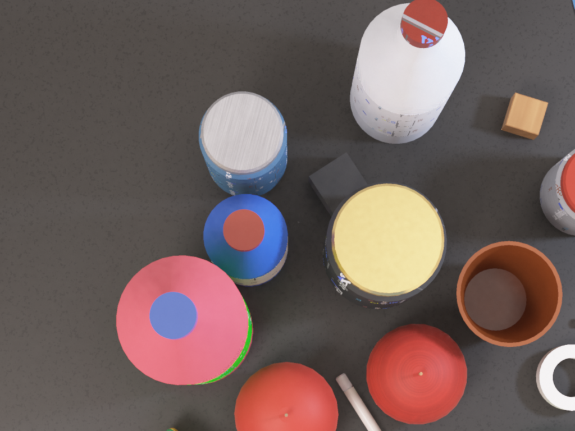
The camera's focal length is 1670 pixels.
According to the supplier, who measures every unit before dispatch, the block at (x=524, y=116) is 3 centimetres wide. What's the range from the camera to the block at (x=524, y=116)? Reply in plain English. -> Along the camera's viewing axis, the block at (x=524, y=116) is 137.7 centimetres out.
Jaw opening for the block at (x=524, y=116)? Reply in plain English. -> The true width of the block at (x=524, y=116) is 3 centimetres.
